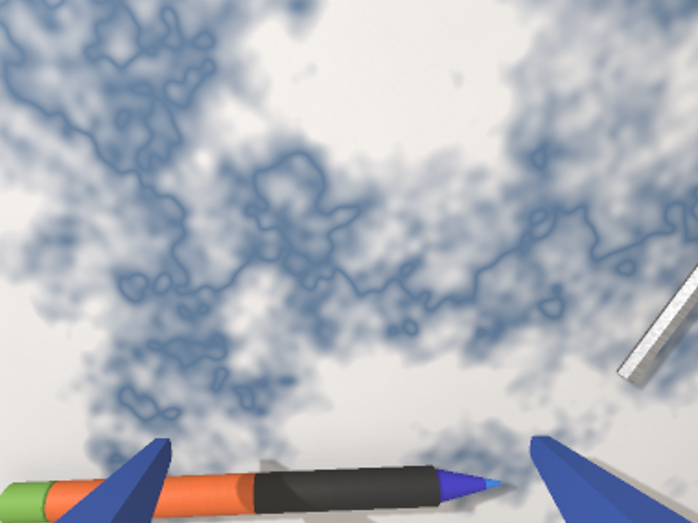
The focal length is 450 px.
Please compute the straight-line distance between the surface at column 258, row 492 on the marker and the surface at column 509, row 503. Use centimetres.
Approx. 7.8 cm
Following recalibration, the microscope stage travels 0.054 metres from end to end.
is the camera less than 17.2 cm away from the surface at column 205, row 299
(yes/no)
Yes
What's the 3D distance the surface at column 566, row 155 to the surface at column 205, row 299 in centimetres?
Approx. 9.9 cm
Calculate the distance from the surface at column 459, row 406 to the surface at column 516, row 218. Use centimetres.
Approx. 5.5 cm
